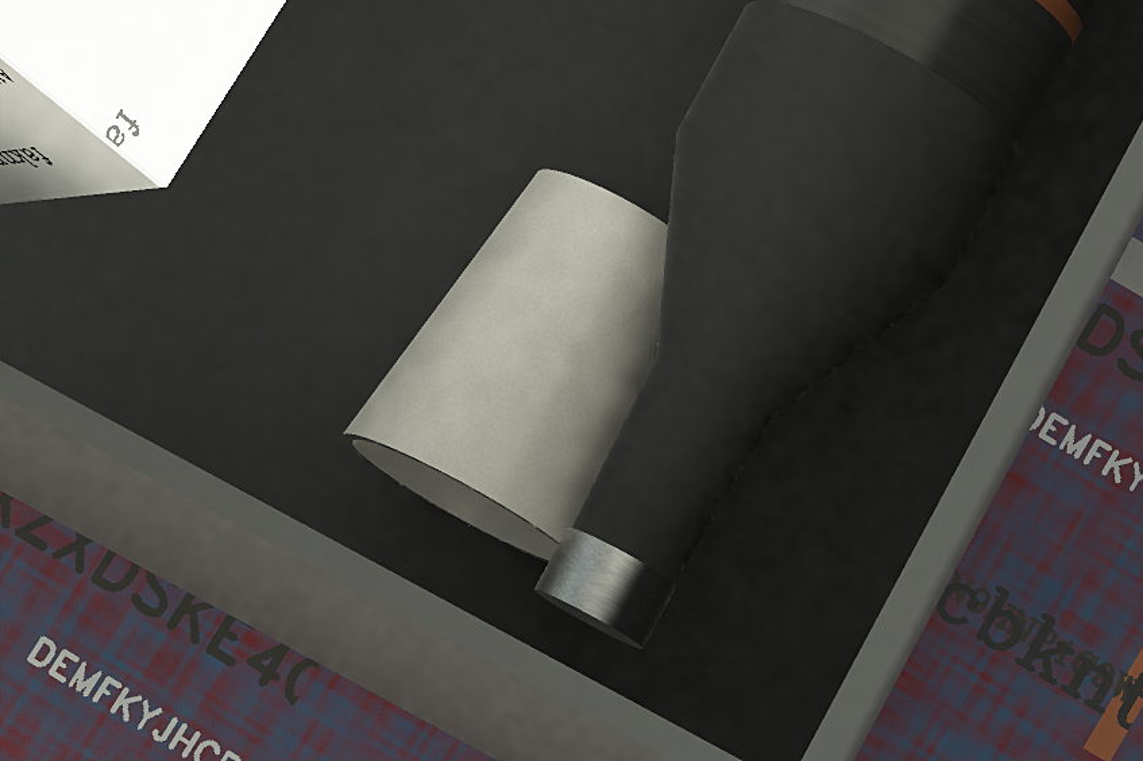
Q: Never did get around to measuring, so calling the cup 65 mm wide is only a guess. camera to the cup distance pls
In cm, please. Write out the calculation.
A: Physical size ≈ 5.4 cm
Edges: (444, 297), (626, 413)
Size in pixels = √((626 - 444)² + (413 - 297)²) = 216 px
Focal length ≈ 4440 px
Depth = focal length × physical size / size in pixels = 4440 × 5.4 / 216 = 111.0 cm
